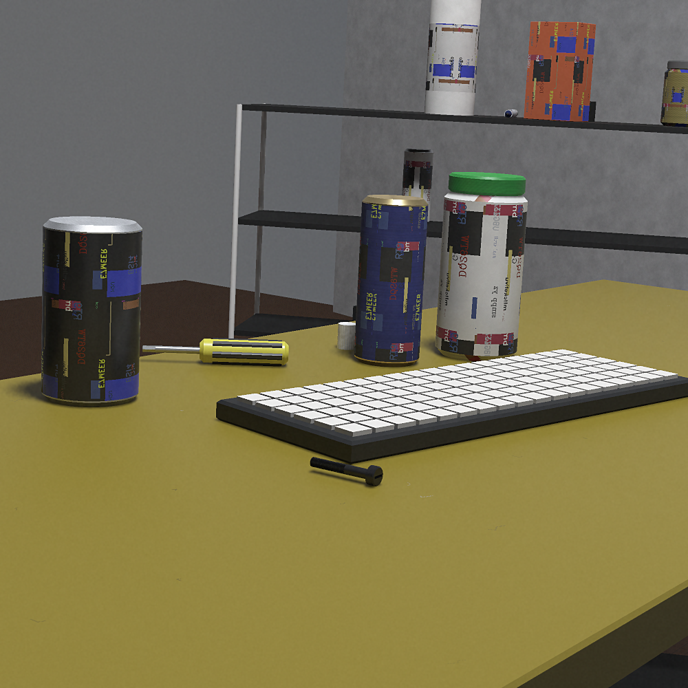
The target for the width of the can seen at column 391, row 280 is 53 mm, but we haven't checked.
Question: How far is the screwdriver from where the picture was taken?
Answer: about 1096 mm

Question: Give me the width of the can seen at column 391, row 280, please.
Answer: about 52 mm

